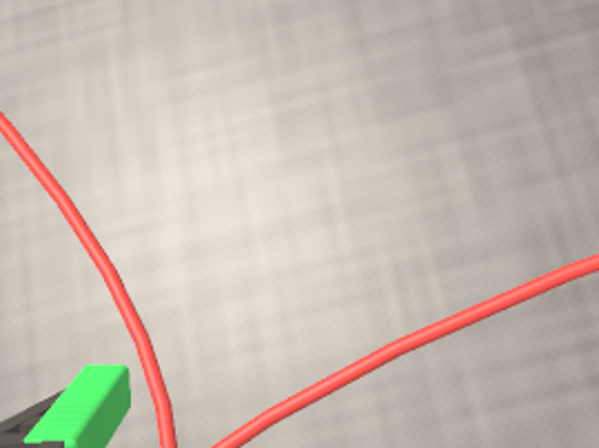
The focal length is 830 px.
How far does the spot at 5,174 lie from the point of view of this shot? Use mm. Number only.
210
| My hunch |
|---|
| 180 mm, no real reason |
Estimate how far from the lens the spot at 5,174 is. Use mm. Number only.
210
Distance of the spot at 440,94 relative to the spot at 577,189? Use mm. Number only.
39
